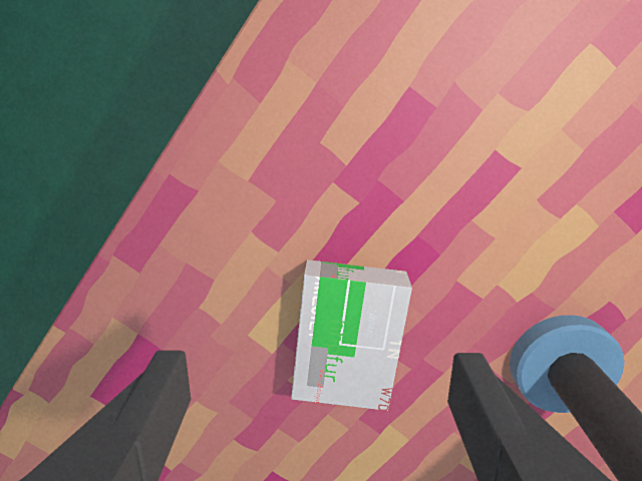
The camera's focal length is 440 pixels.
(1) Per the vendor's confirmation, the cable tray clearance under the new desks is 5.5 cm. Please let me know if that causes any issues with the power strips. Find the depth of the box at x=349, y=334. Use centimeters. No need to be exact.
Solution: About 36 cm.
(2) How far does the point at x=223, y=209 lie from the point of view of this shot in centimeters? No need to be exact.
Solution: About 36 cm.
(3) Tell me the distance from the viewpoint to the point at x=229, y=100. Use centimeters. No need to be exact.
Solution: About 33 cm.
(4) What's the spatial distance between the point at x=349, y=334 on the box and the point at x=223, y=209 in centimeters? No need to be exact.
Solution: About 15 cm.
